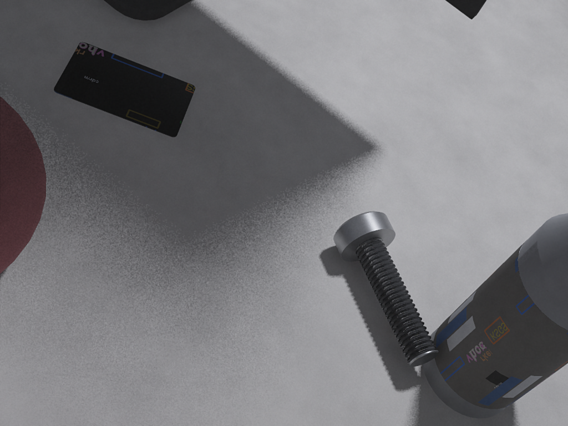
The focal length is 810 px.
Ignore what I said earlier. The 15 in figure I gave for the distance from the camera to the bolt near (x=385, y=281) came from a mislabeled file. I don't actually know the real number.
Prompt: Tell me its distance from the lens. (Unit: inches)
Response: 19.6 in

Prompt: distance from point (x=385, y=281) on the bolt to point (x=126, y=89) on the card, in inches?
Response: 8.7 in

